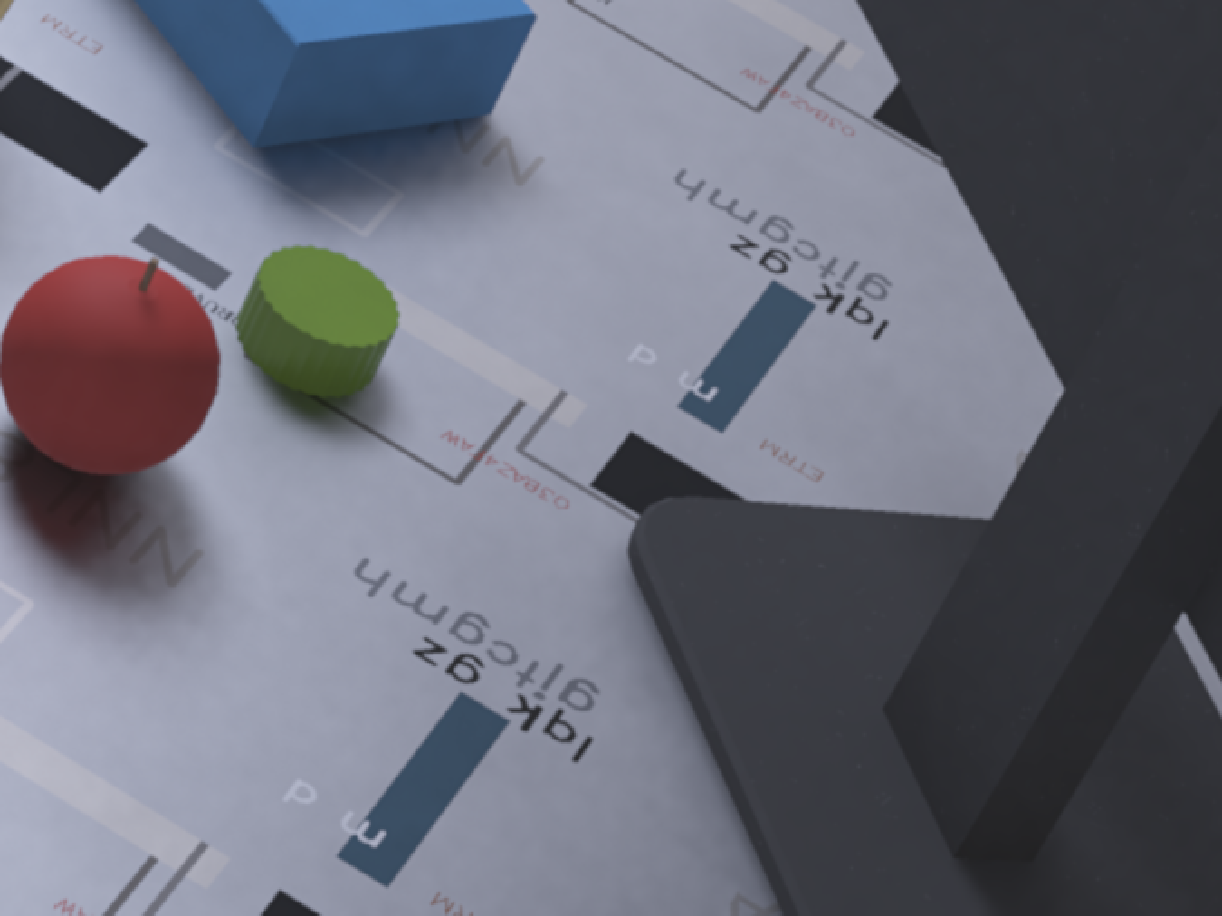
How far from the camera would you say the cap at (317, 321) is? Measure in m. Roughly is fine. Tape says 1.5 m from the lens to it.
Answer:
1.5 m
